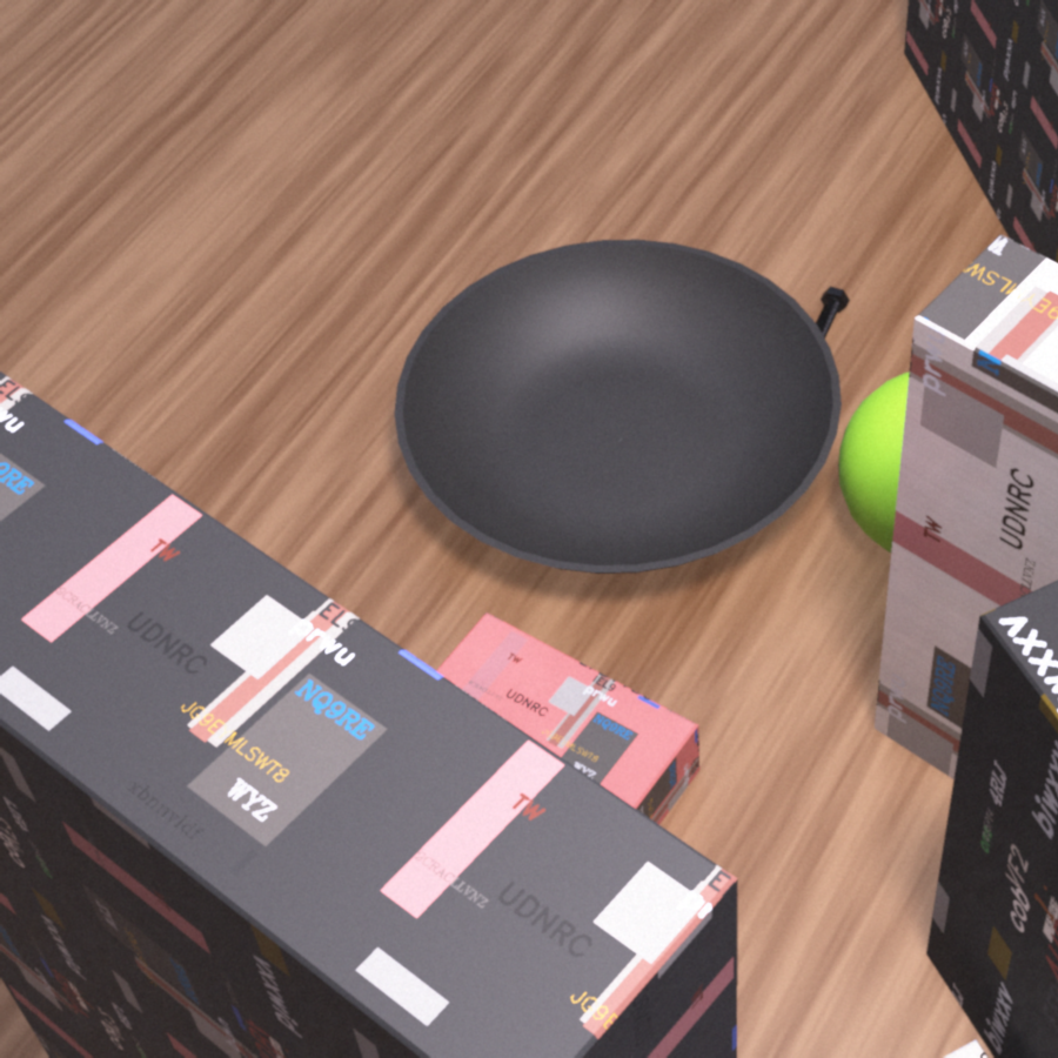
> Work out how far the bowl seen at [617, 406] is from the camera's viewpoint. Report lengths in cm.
approximately 76.8 cm
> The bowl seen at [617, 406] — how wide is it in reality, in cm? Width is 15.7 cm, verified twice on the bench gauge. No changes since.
15.7 cm
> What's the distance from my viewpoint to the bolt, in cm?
approximately 79.4 cm
